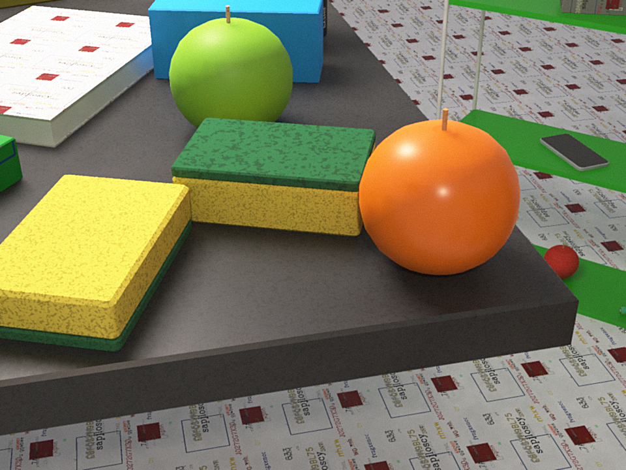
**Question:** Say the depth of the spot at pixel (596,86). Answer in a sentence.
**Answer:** The range from the camera to the spot at pixel (596,86) is 2783 millimetres.

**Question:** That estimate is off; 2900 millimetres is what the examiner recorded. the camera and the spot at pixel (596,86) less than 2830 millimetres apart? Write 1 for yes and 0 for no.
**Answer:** 0

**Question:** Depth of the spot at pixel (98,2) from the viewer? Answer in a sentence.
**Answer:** The distance between the lens and the spot at pixel (98,2) is 848 millimetres.

